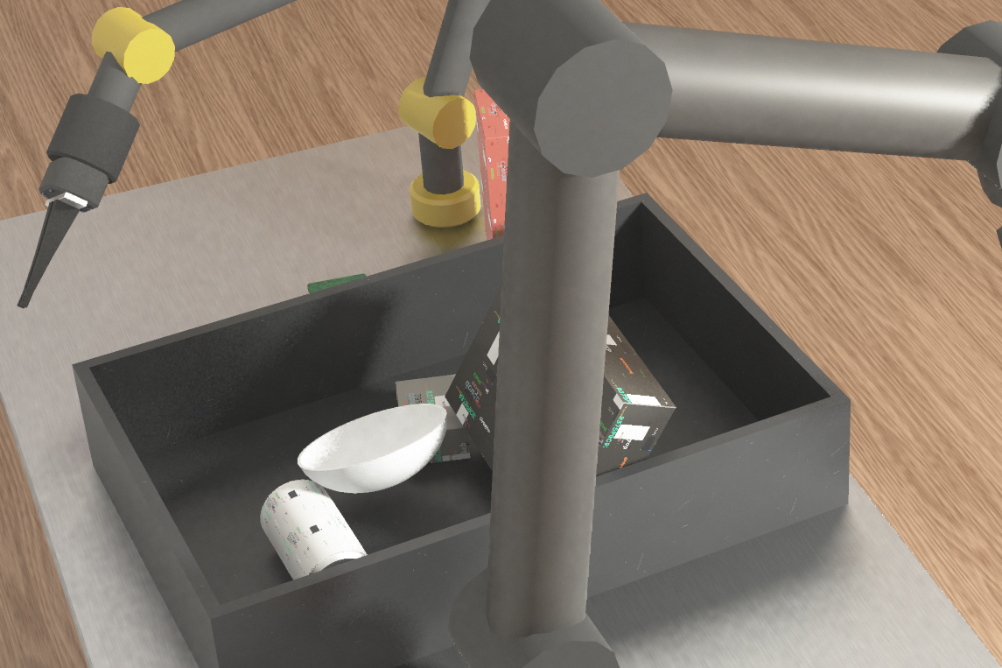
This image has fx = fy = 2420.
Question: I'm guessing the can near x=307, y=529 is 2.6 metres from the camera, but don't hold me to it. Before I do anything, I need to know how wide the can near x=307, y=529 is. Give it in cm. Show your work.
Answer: Depth ≈ 214.4 cm
Edges: (275, 549), (338, 511)
Apparent size = √((338 − 275)² + (549 − 511)²) = 74 px
Actual size = depth × apparent size / focal length = 214.4 × 74 / 2420 = 6.6 cm
